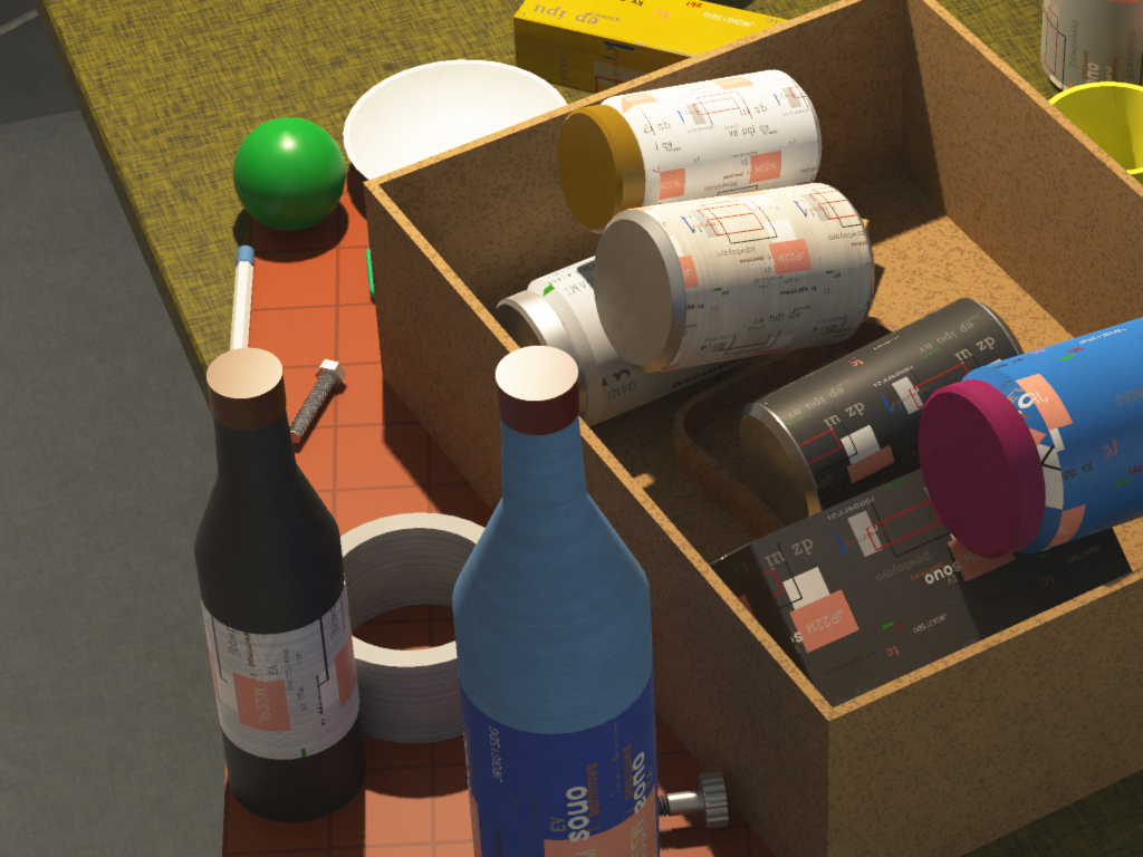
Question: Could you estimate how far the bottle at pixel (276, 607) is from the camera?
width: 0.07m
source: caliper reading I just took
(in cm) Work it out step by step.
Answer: True span ≈ 7.0 cm (your figure)
Edge pixels: (200, 594), (344, 576)
Apparent span = √((344 − 200)² + (594 − 576)²) = 145 px
Focal length ≈ 3790 px
Depth = focal length × true span / apparent span = 3790 × 7.0 / 145 = 183.0 cm
